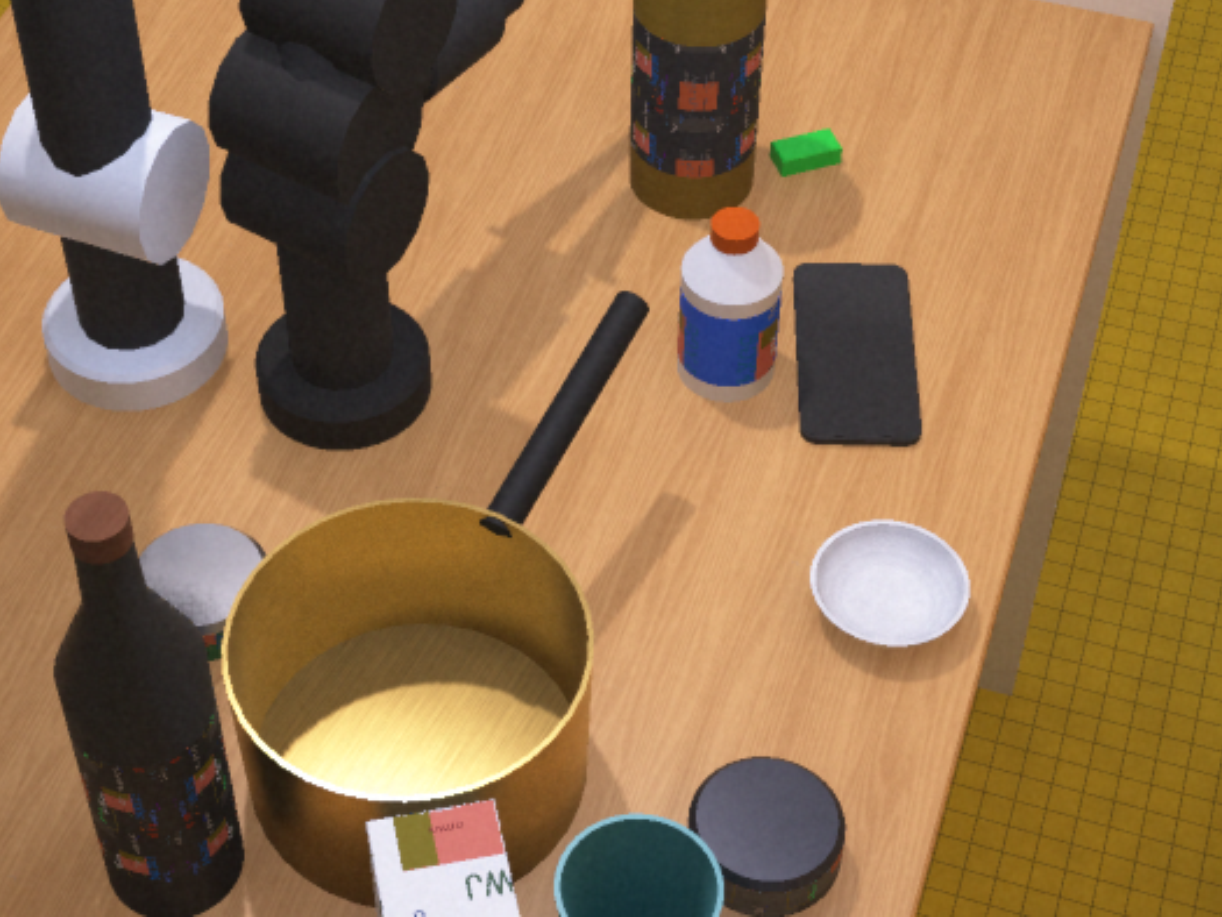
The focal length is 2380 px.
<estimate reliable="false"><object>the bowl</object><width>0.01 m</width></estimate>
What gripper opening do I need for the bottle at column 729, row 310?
0.06 m
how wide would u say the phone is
0.08 m
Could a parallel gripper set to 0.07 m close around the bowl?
no
